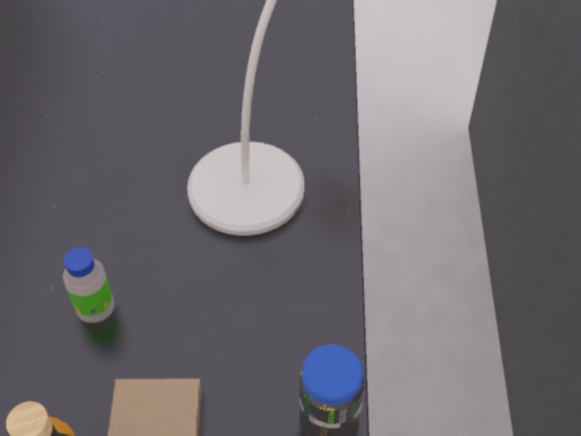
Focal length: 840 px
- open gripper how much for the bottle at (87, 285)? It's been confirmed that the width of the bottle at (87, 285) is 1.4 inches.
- 1.4 inches
